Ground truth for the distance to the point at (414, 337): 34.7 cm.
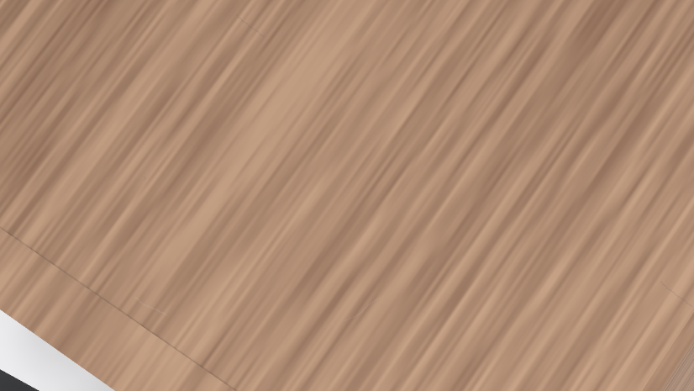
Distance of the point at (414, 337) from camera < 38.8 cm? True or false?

True.

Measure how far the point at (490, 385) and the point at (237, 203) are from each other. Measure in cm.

About 6.7 cm.

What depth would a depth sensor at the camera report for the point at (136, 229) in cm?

About 36.1 cm.

